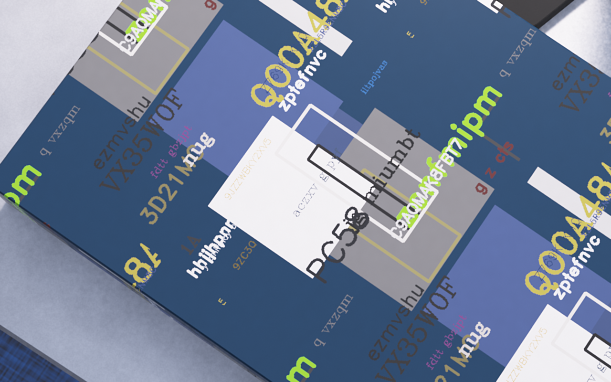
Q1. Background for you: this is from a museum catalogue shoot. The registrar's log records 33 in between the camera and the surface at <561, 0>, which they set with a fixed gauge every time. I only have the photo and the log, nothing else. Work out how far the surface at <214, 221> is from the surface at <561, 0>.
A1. Approximately 9.6 in

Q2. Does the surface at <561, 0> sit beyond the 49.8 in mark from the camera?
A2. Nope

